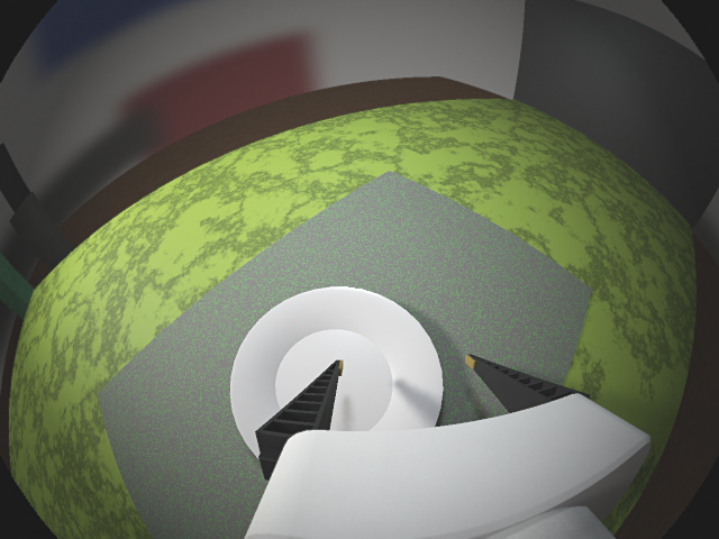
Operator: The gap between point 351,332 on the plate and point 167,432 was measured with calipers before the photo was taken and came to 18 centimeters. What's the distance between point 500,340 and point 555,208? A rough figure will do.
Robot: approximately 23 centimeters
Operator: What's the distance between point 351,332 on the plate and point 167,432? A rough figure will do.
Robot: 18 centimeters
